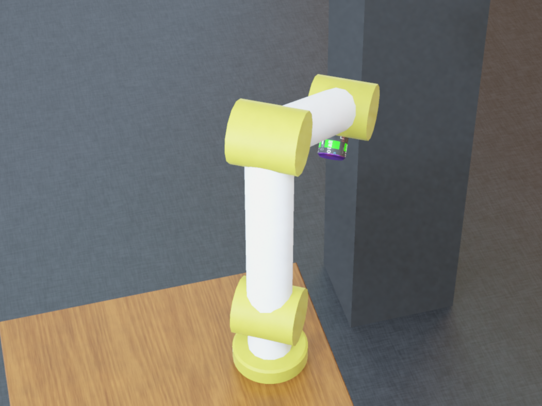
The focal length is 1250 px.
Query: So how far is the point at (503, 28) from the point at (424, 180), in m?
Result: 1.55 m
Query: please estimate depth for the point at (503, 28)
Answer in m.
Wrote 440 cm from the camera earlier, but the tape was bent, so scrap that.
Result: 4.54 m
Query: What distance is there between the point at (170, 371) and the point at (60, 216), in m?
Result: 1.75 m
